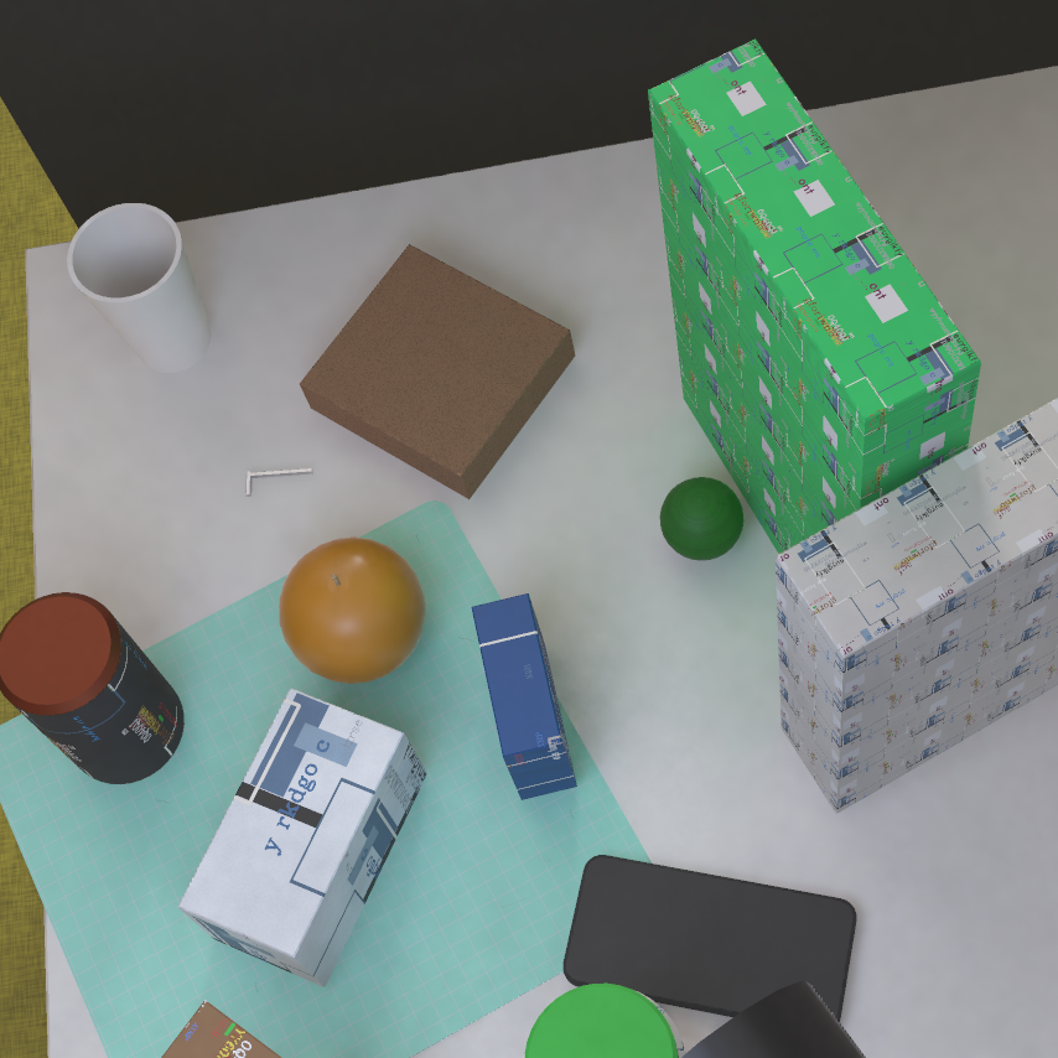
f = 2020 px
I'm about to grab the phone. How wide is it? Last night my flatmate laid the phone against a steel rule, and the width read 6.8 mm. Roughly 6.8 cm. The 6.8 mm figure must have the wrong number or unit.
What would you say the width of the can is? ~6.4 cm
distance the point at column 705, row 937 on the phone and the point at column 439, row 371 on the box ~35.7 cm
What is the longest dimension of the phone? ~14.3 cm
